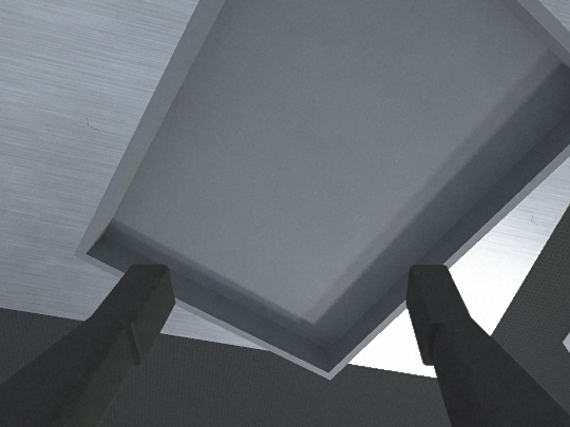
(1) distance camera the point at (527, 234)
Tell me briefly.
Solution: Its depth is about 311 mm.
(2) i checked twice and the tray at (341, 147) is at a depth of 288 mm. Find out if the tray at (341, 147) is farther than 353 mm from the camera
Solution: no
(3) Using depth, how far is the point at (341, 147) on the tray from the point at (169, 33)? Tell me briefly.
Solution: I get 133 mm.
